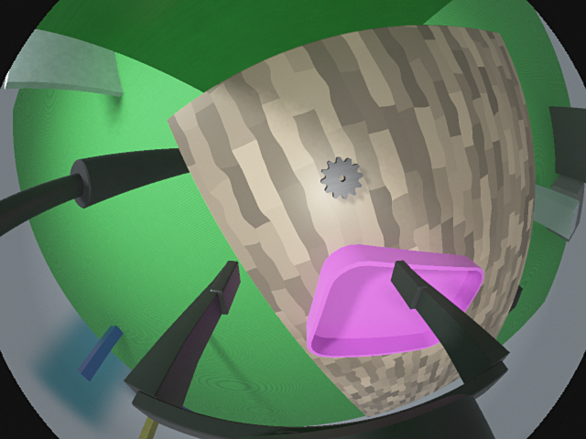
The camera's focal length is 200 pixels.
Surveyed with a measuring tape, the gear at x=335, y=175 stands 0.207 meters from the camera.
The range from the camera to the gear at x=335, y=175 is 0.207 meters.
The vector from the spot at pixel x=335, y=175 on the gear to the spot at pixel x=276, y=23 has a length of 0.303 meters.
